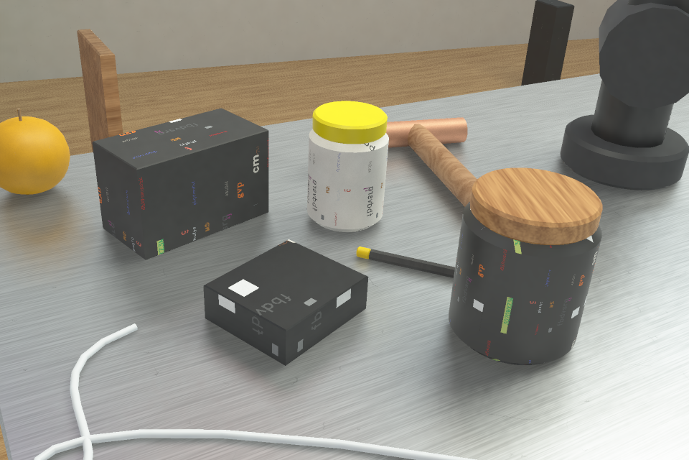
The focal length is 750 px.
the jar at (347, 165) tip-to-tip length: 106 mm
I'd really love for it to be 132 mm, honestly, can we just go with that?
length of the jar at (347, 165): 106 mm
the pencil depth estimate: 570 mm
